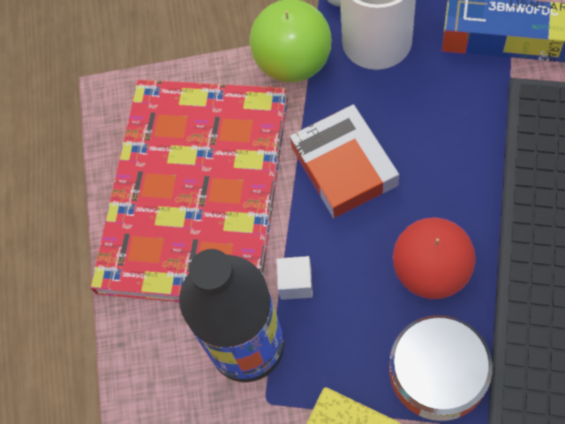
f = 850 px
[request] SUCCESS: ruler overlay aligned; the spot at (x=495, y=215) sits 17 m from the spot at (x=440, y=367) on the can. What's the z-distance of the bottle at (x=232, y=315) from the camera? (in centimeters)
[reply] The camera is 61.3 cm from the bottle at (x=232, y=315).
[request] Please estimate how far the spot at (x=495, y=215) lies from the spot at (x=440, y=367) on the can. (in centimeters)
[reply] About 16.9 cm, going by the photo. Is 17 m a typo?
